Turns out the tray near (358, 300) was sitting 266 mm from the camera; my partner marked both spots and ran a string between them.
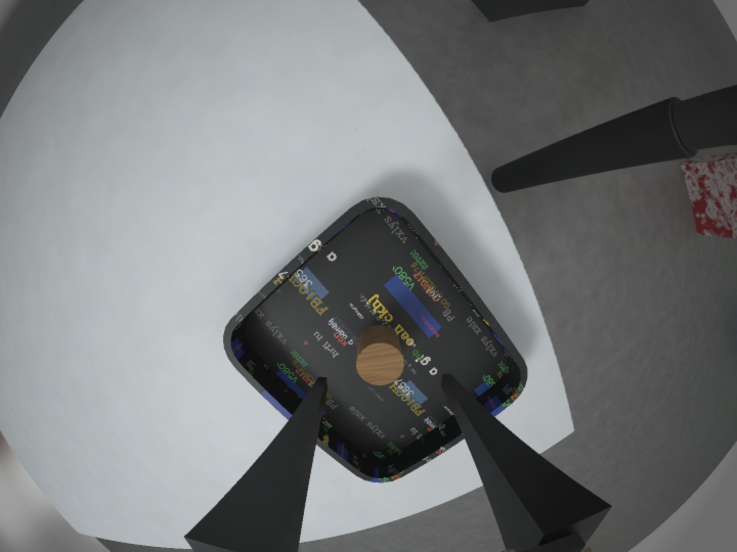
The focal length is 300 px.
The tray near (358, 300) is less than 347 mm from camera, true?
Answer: yes
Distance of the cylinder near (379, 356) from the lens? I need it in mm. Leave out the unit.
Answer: 228
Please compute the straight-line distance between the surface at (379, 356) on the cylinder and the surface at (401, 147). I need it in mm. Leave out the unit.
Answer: 178
